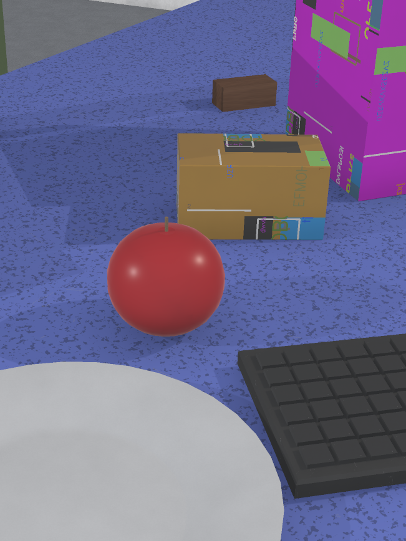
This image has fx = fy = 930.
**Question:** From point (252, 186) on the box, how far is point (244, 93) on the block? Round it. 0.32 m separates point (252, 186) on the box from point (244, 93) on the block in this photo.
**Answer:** 0.32 m

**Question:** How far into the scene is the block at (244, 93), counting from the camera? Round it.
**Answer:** 1.06 m

